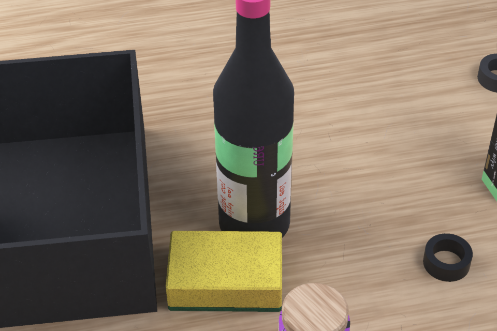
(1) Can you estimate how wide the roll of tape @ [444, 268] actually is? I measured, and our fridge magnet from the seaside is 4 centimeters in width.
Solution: I'd say 4.6 centimeters.
